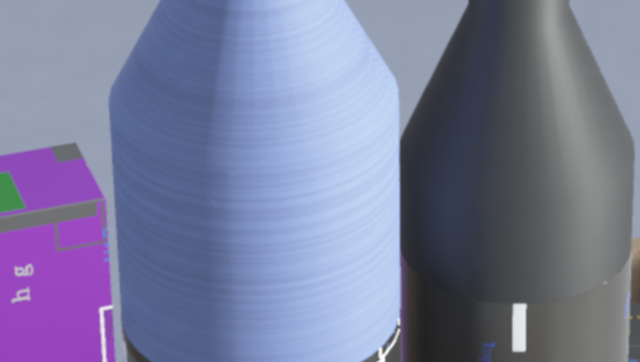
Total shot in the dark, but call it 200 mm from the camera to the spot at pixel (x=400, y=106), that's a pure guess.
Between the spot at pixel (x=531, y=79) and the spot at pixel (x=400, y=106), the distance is 2979 mm.
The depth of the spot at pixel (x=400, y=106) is 4019 mm.
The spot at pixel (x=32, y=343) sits 1732 mm from the camera.
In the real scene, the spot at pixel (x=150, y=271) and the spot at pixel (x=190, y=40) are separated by 76 mm, point to point.
